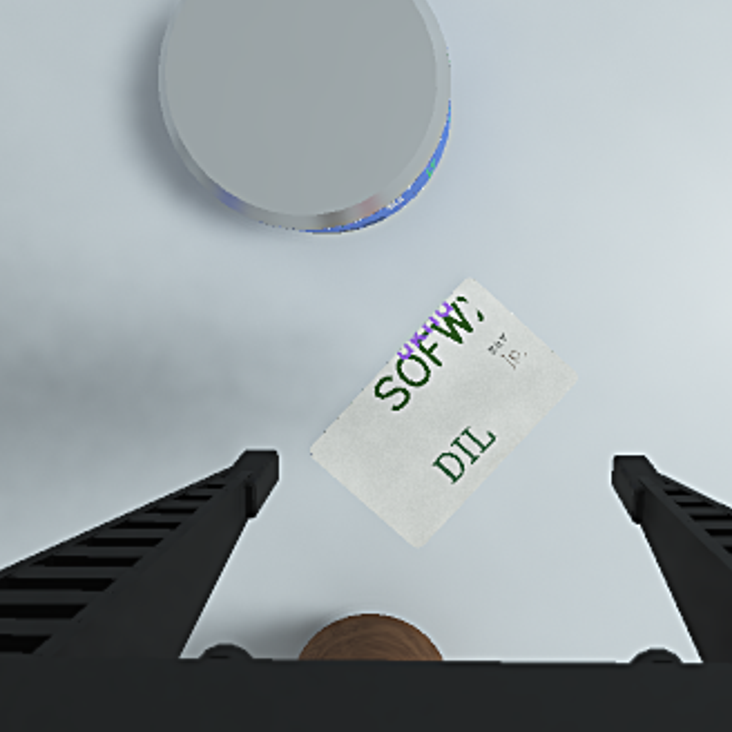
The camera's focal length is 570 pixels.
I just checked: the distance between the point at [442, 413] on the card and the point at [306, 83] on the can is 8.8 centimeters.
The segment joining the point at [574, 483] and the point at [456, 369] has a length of 4.5 centimeters.
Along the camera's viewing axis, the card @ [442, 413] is 15.5 centimeters out.
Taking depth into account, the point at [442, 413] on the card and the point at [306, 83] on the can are 8.8 centimeters apart.
